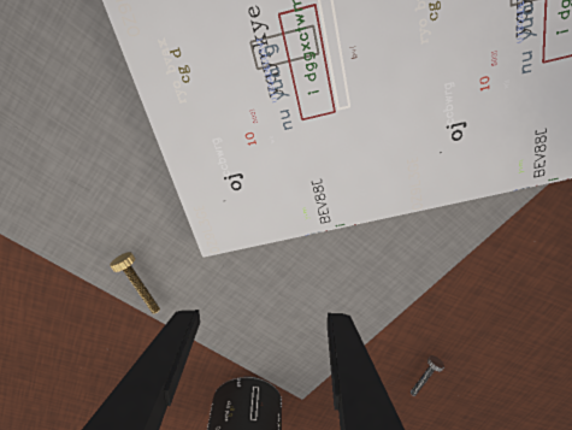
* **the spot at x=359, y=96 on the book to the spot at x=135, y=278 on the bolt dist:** 6.8 inches
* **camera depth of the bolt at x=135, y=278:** 9.7 inches
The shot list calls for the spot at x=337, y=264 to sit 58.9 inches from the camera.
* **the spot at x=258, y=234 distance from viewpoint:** 8.9 inches
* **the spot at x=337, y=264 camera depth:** 10 inches
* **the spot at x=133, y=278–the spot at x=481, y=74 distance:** 8.9 inches
